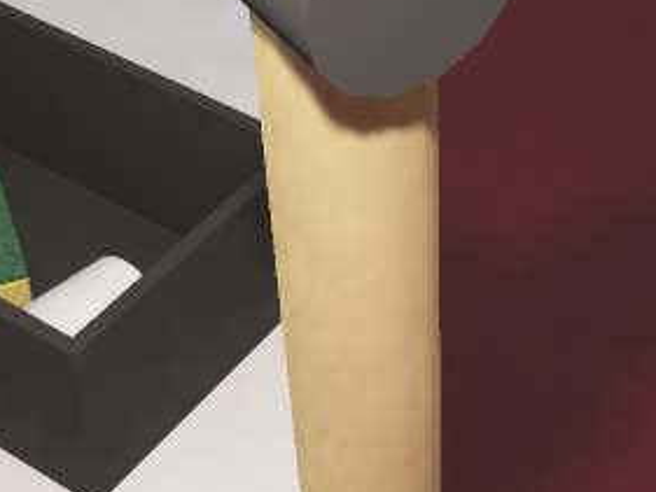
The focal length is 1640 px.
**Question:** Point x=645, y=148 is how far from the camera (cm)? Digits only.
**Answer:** 221.5

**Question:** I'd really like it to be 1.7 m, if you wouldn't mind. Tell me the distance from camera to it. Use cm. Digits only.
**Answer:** 221.5

